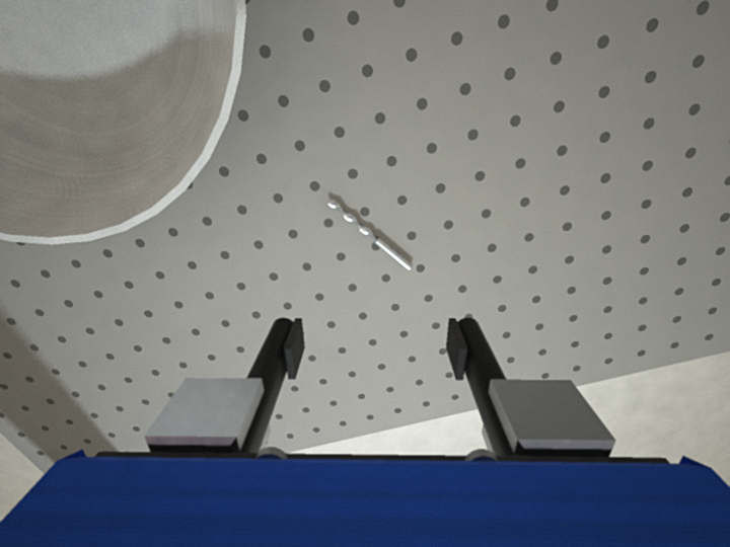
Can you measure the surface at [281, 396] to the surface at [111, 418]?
128 millimetres
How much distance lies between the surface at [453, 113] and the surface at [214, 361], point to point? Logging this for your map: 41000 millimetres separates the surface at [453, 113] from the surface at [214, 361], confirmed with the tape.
I think there's been a mix-up: it looks like 209 millimetres, not 41000 millimetres.
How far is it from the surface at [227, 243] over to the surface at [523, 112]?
170 millimetres
